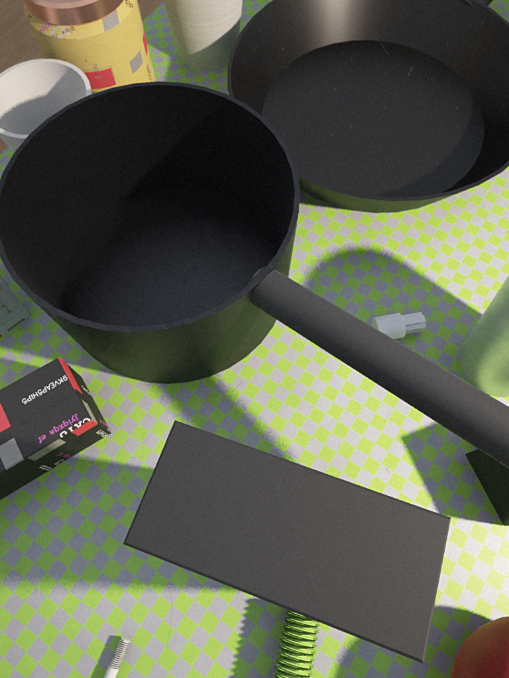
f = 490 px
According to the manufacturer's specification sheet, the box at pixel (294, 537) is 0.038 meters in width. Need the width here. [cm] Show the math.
Actual size ≈ 3.8 cm (given)
Answer: 3.8 cm
